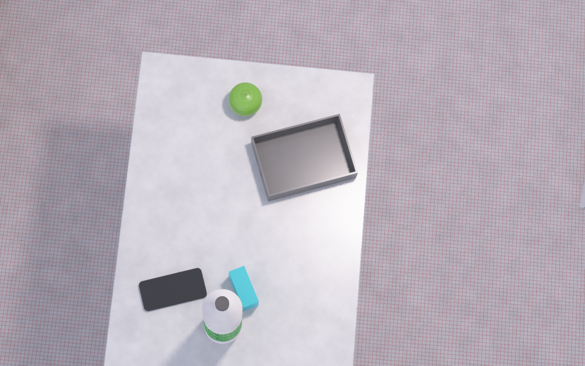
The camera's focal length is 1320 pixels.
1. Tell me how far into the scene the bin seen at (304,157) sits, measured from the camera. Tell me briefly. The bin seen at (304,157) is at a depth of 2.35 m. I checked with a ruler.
Measured from the camera, the bin seen at (304,157) is 2.35 m away.
